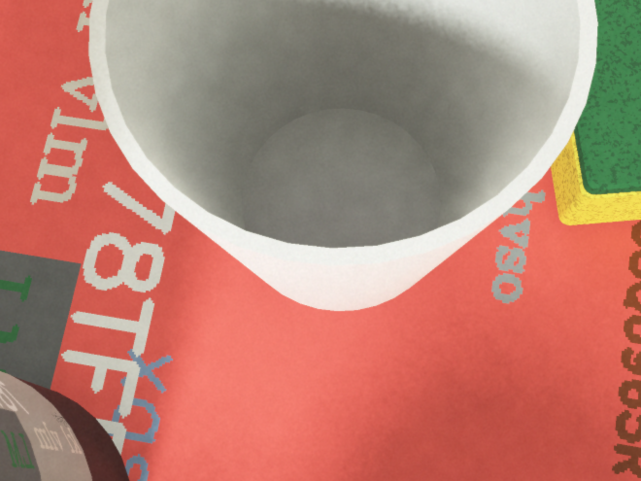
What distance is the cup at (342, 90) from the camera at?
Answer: About 26.8 cm
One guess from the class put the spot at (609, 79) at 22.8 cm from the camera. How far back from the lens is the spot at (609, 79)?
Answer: About 24.4 cm
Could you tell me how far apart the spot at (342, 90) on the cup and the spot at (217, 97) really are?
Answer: About 4.8 cm
